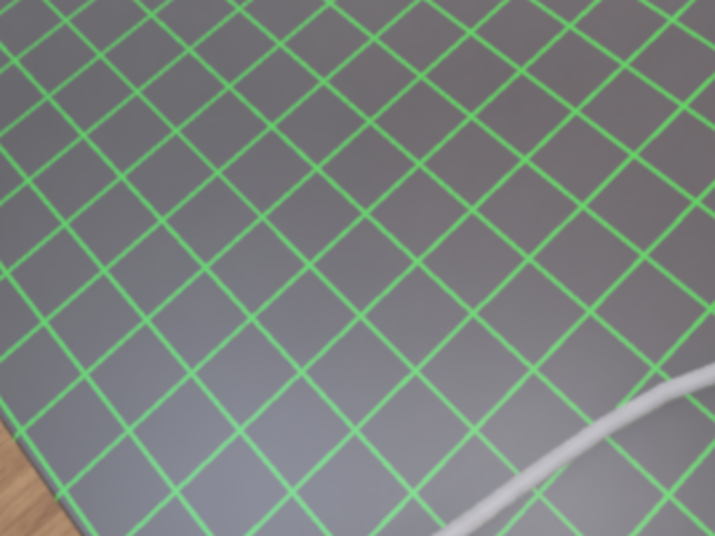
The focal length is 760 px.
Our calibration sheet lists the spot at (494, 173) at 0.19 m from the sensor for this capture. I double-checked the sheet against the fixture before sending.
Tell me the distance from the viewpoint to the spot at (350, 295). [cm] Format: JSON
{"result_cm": 18.6}
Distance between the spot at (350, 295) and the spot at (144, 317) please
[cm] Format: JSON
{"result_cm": 5.2}
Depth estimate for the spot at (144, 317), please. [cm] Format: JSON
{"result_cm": 19.5}
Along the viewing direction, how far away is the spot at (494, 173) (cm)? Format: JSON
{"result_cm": 19}
